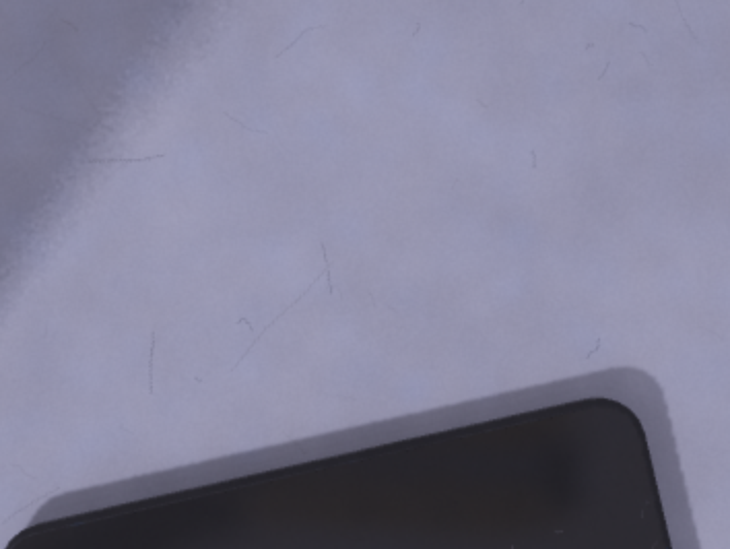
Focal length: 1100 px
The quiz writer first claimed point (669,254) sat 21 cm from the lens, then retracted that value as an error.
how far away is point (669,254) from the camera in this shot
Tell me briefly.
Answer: Its depth is about 26.2 cm.
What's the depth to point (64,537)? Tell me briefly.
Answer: 25.6 cm.
